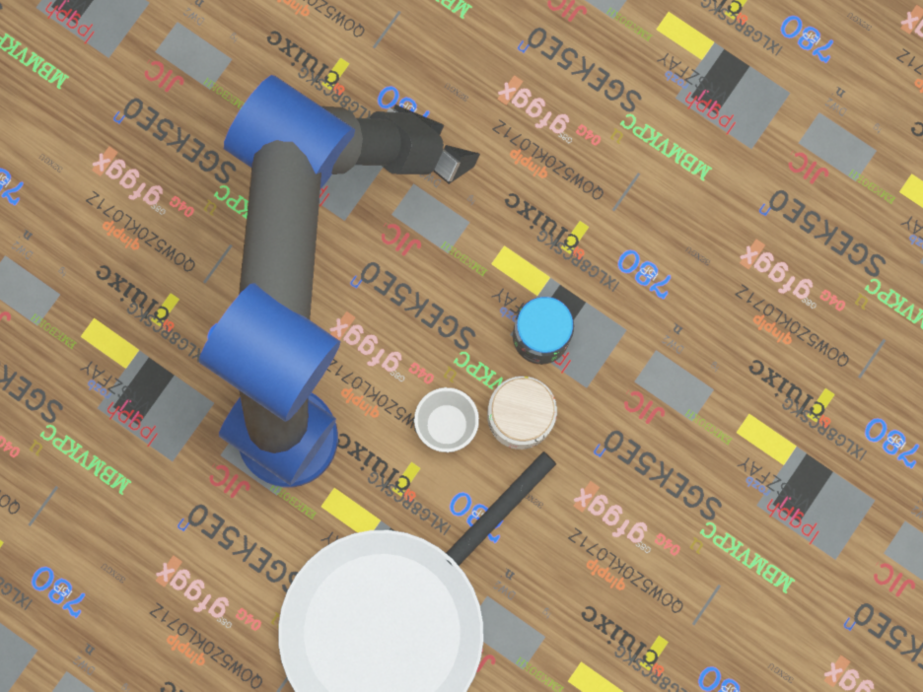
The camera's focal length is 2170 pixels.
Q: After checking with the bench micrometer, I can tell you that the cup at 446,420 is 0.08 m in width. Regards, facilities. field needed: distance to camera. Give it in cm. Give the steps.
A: Physical span = 8.0 cm (as stated)
Edge pixels: (415, 419), (477, 419)
Span in pixels = 477 - 415 = 62 px
Depth = focal length * physical span / span in pixels = 2170 * 8.0 / 62 = 280.0 cm
